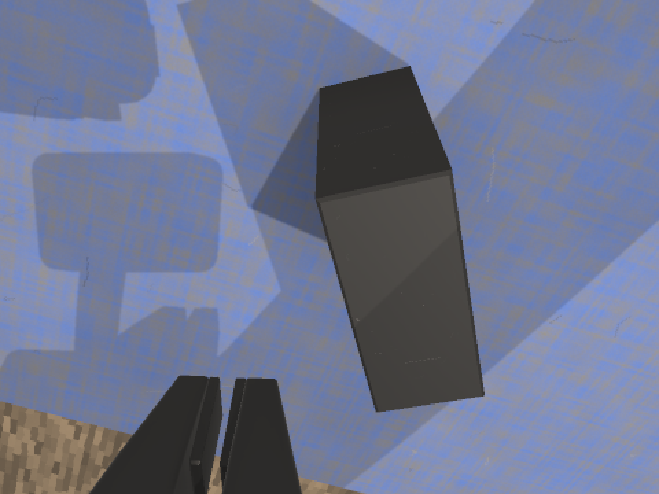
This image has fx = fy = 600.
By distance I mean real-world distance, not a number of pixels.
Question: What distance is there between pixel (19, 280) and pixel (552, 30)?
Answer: The 3D distance between pixel (19, 280) and pixel (552, 30) comes to 20.4 cm.

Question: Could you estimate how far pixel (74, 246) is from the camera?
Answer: The distance between the lens and pixel (74, 246) is 21.7 cm.

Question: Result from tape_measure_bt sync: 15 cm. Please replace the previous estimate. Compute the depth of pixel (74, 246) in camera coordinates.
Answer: The depth of pixel (74, 246) is 15 cm.

